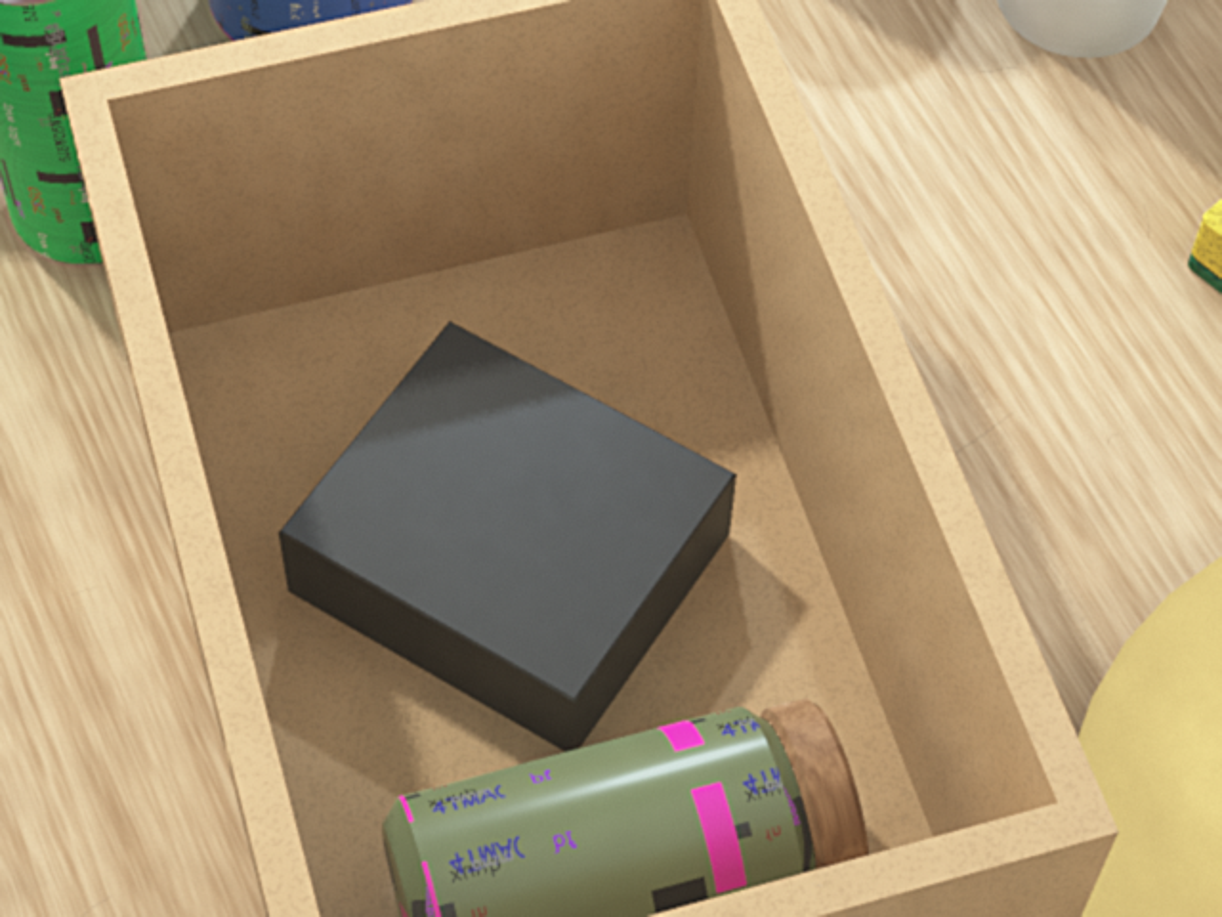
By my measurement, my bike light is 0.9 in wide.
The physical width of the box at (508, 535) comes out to 4.2 in.
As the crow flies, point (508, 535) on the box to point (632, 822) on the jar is 4.3 in.
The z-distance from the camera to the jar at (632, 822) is 27.6 in.
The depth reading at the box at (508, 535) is 30.5 in.
